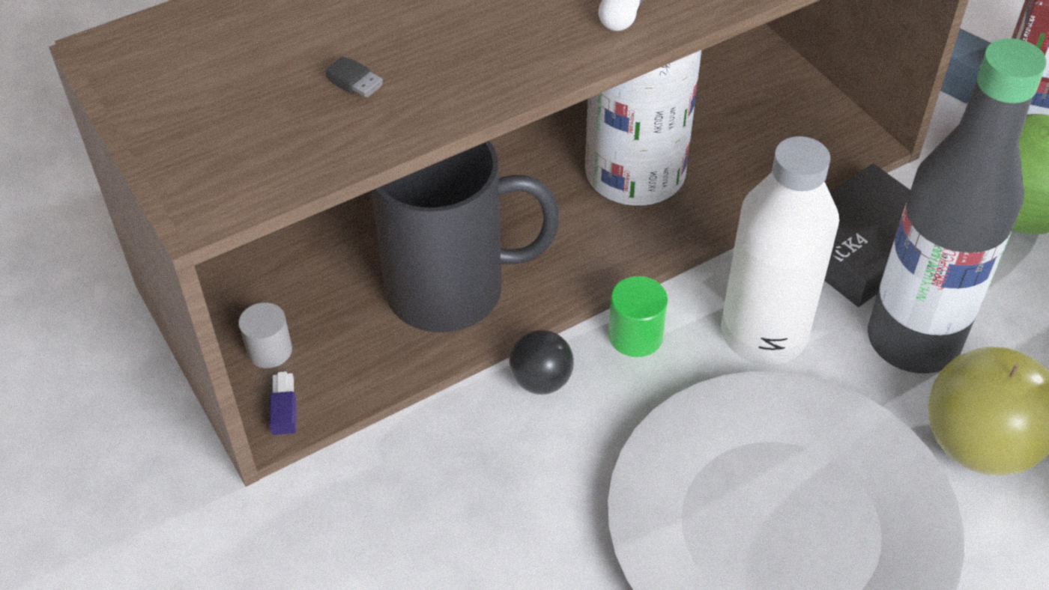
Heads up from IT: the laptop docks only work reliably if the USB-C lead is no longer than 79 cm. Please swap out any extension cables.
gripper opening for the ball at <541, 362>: 3.8 cm
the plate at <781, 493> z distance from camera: 77.5 cm
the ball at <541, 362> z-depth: 79.6 cm
